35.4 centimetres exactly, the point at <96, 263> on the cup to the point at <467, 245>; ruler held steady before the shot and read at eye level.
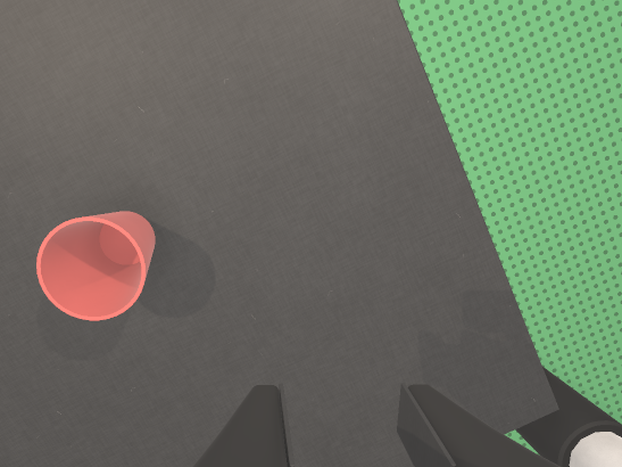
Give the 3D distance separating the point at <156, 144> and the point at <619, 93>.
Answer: 136.2 centimetres
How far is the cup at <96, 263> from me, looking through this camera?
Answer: 37.3 centimetres
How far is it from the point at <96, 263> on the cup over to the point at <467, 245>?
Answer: 35.4 centimetres
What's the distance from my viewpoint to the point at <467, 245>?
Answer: 45.7 centimetres
